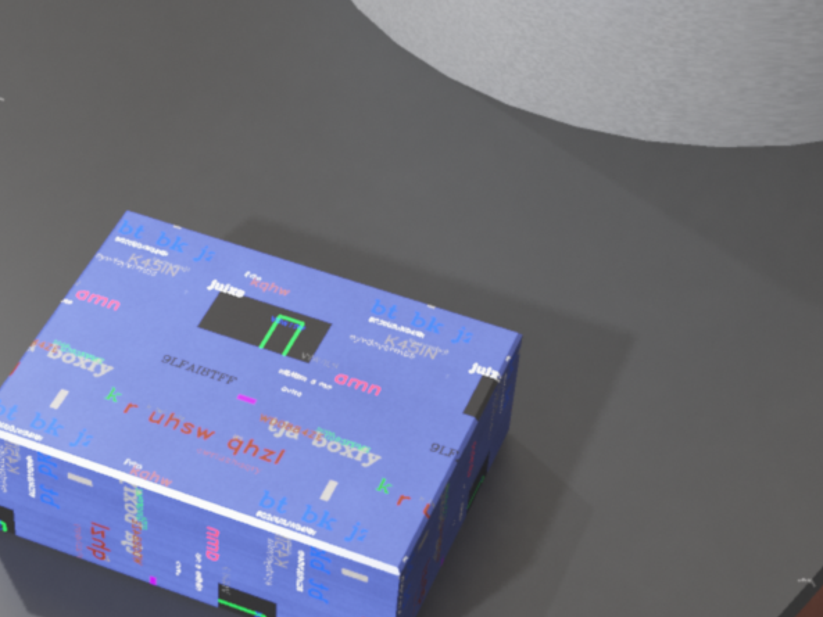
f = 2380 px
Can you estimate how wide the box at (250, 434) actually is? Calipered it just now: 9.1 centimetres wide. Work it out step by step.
Physical span = 9.1 cm (from the question)
Answer: 9.1 cm
